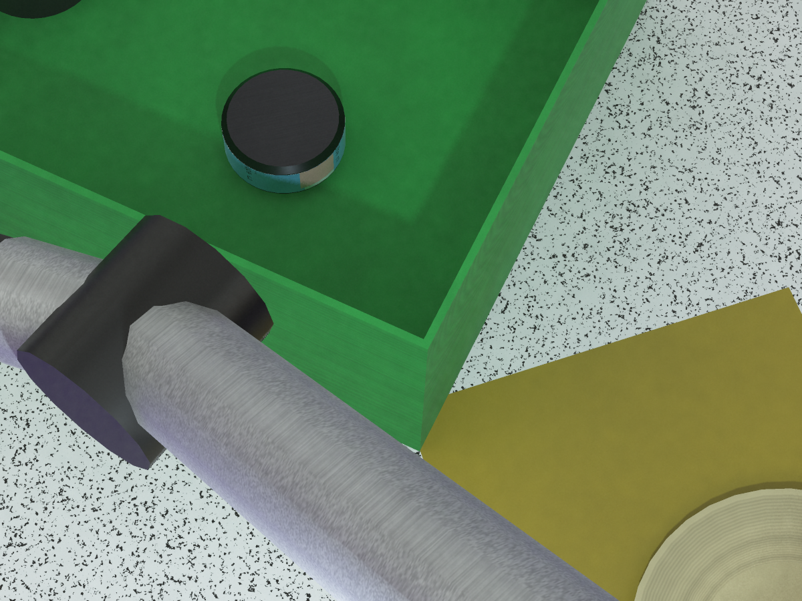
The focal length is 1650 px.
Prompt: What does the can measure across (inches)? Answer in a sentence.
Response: Measured across, the can comes to 3 inches.

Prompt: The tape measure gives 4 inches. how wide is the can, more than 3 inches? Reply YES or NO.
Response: YES

